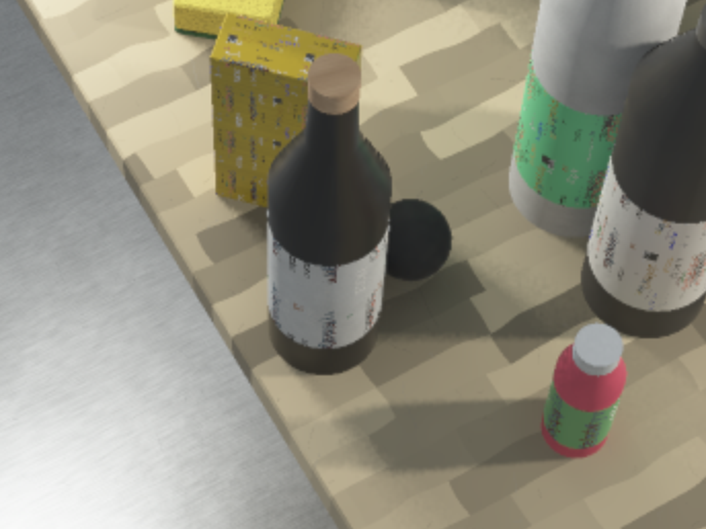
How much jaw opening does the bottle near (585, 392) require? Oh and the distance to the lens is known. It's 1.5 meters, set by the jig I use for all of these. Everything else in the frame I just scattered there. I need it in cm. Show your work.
Distance ≈ 150.0 cm (from the question)
Opposite edges: (553, 381), (618, 400)
Apparent size = sqrt((618 - 553)^2 + (400 - 381)^2) = 68 px
Focal length ≈ 2110 px
True size = distance * apparent size / focal length = 150.0 * 68 / 2110 = 4.8 cm
